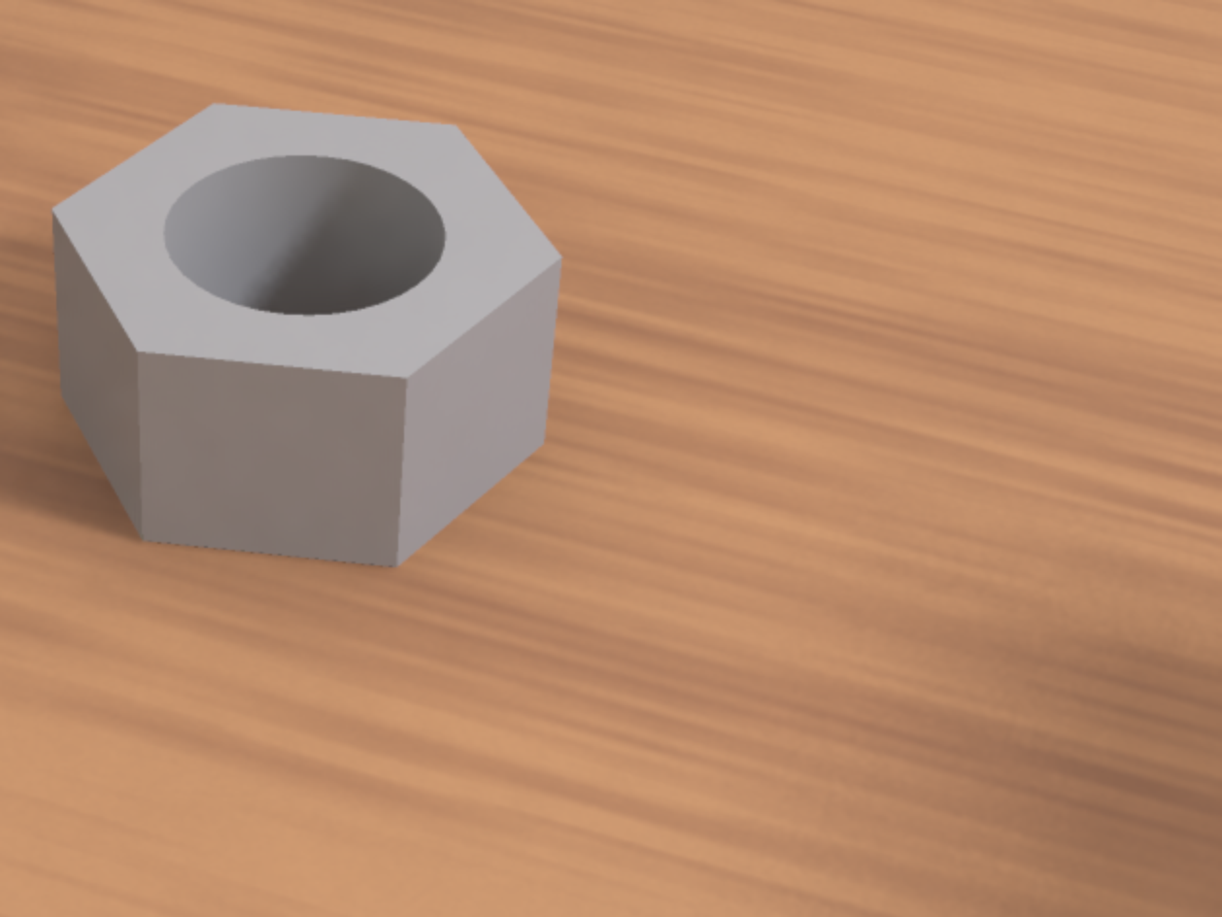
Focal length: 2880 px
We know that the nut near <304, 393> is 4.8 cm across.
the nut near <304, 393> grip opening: 4.8 cm
